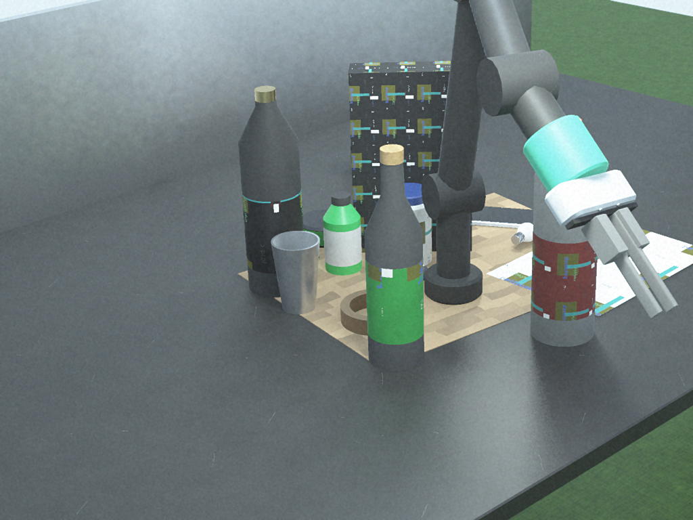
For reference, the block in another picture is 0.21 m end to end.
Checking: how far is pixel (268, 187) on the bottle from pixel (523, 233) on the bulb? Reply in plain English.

It comes to 0.45 m.

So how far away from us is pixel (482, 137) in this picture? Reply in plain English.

2.55 m from the camera.

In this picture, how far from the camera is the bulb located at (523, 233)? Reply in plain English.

2.07 m from the camera.

